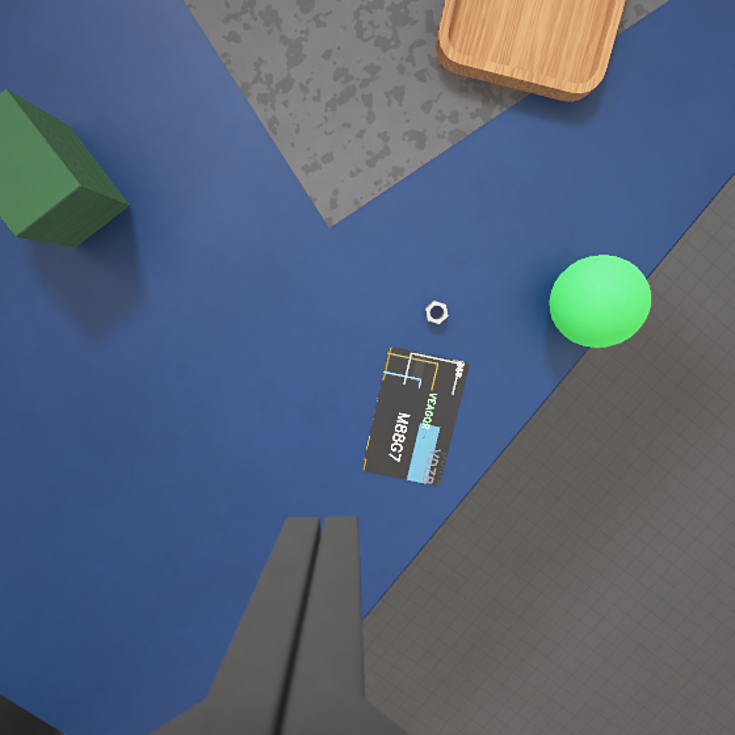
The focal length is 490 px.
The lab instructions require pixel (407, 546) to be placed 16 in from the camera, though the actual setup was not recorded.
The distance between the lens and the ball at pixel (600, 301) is 10 in.
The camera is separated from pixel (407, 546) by 13 in.
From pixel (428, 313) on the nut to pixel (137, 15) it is 10 in.
